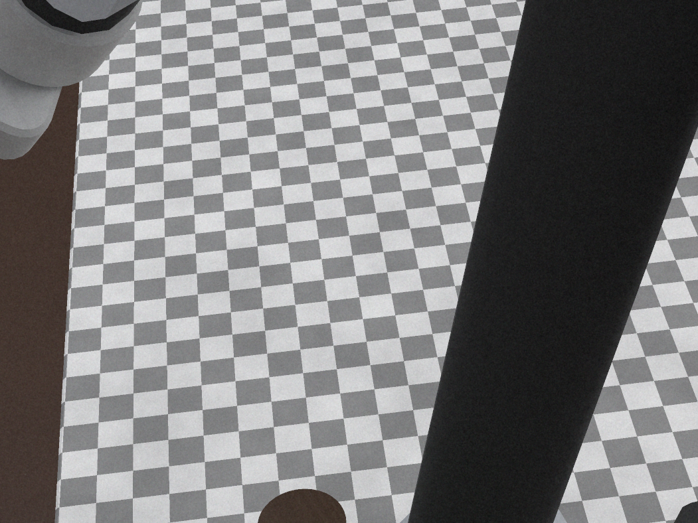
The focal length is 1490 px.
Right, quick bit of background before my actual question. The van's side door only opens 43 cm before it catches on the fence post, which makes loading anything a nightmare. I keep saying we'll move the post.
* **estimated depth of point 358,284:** 104.1 cm
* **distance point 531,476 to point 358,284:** 46.7 cm
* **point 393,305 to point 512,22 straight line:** 36.7 cm
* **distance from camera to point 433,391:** 96 cm
